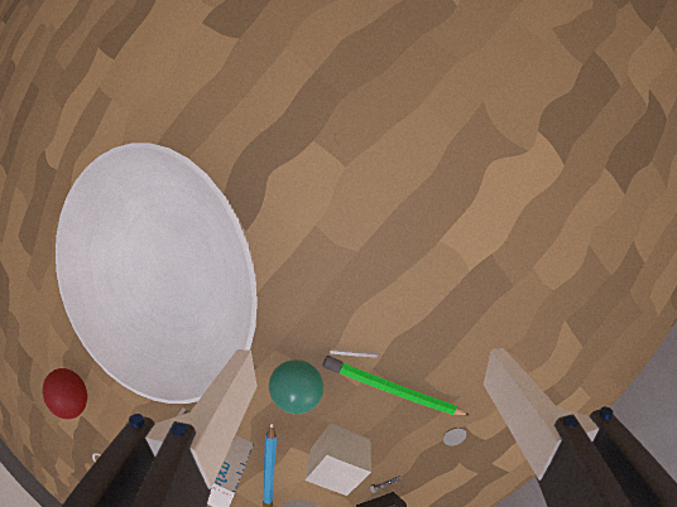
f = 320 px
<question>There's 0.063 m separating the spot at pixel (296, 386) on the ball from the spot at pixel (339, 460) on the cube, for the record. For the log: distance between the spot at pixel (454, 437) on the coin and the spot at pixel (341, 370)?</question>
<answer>0.109 m.</answer>
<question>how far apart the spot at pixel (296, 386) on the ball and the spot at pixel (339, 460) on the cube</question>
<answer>0.063 m.</answer>
